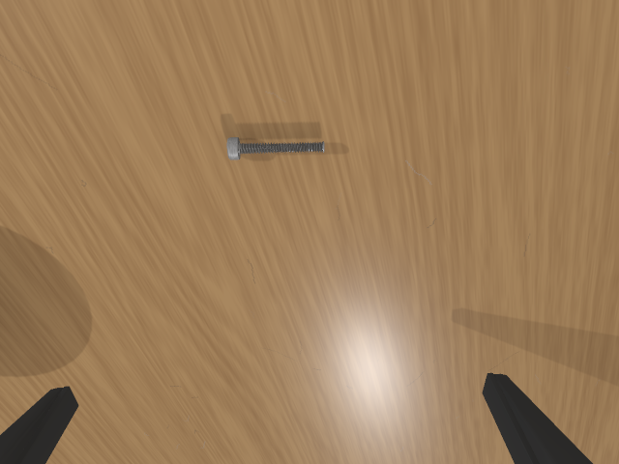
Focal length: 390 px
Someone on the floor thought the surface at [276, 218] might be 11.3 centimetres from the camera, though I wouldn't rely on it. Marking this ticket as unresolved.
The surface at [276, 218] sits 15.6 centimetres from the camera.
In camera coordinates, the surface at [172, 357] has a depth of 19 centimetres.
